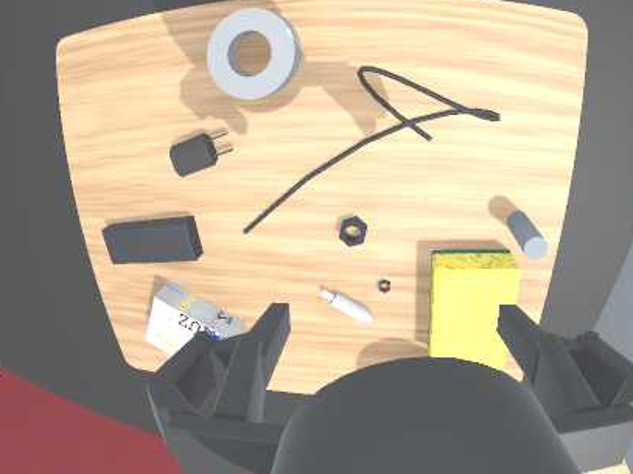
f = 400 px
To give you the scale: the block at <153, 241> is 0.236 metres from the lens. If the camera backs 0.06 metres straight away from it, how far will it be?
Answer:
0.296 metres
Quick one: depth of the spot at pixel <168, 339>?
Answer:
0.256 metres
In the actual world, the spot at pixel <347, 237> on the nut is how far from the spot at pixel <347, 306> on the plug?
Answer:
0.044 metres
